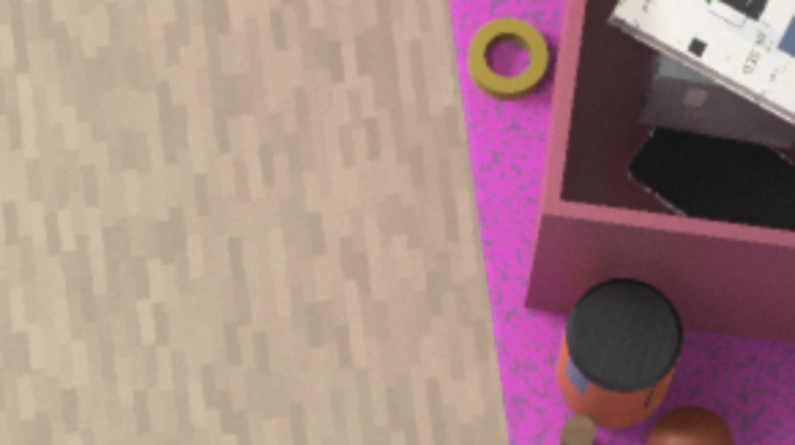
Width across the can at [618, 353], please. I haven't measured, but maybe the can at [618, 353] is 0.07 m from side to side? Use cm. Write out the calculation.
Depth ~ 212.9 cm
Endpoints: (562, 335), (674, 372)
Apparent size = sqrt((674 - 562)**2 + (372 - 335)**2) = 118 px
Focal length ~ 3410 px
True size = depth * apparent size / focal length = 212.9 * 118 / 3410 = 7.4 cm
